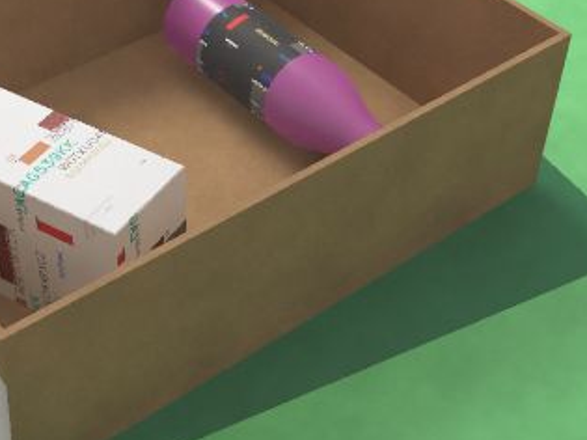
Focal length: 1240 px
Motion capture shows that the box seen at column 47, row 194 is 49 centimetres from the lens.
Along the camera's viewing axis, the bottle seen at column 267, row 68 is 61 centimetres out.
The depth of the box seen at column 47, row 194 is 49 centimetres.
